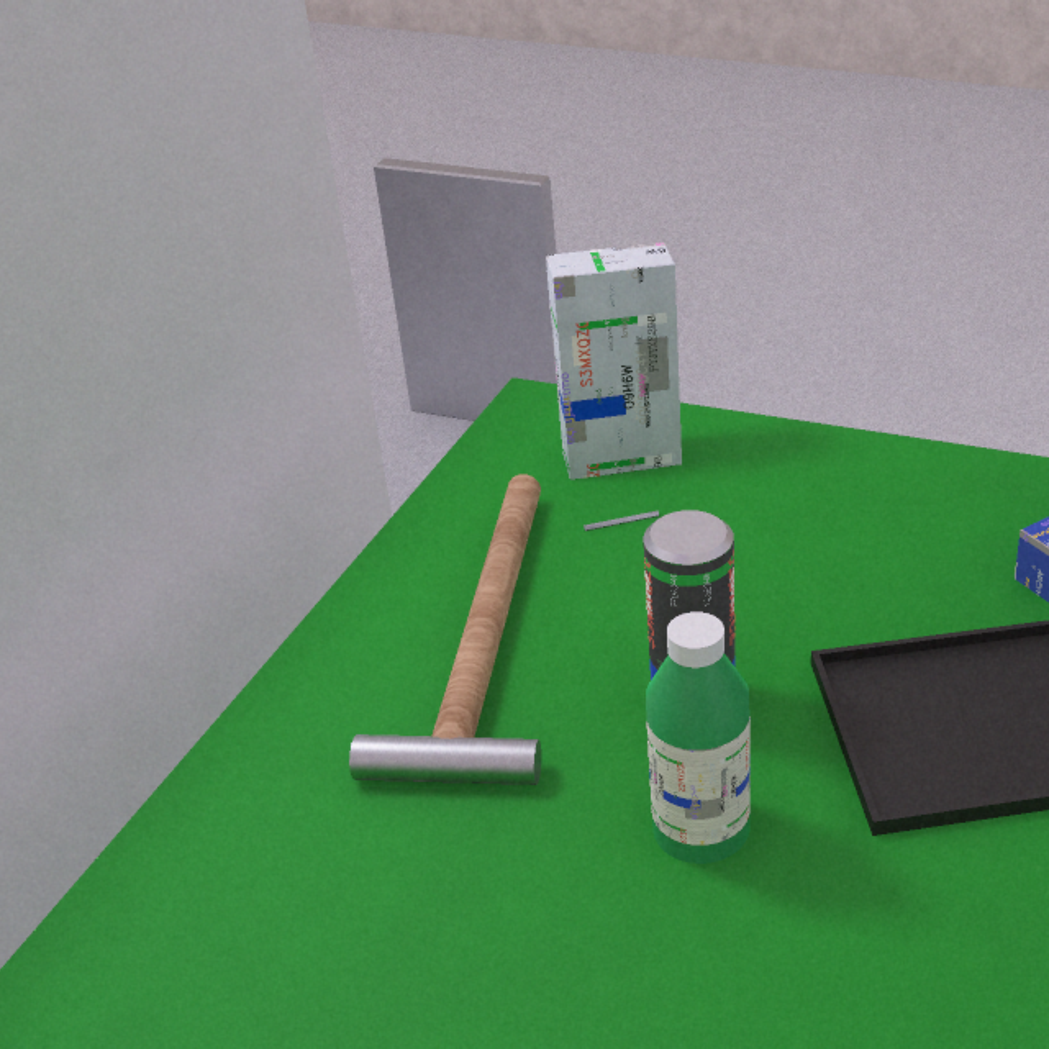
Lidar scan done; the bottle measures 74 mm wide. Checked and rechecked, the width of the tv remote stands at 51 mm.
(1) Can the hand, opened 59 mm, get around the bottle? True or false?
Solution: False
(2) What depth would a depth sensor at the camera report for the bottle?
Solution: 1091 mm
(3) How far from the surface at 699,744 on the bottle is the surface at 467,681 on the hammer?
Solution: 286 mm
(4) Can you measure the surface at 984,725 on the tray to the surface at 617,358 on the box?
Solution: 544 mm
